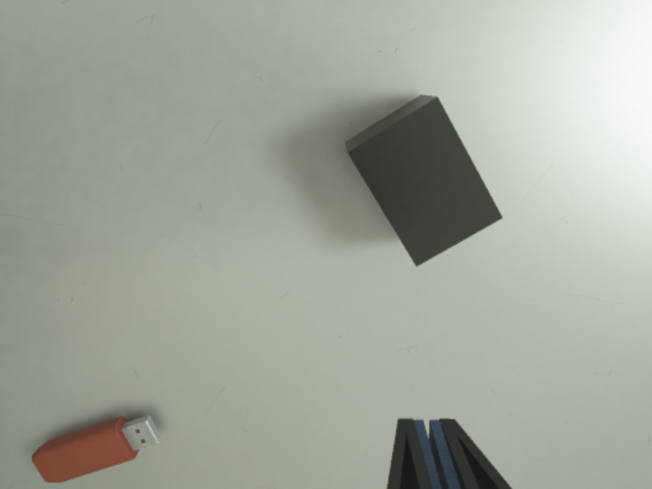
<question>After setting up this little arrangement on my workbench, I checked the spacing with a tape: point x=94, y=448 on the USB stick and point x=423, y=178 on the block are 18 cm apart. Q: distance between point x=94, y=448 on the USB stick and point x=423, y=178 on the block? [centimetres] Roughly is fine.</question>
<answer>18</answer>
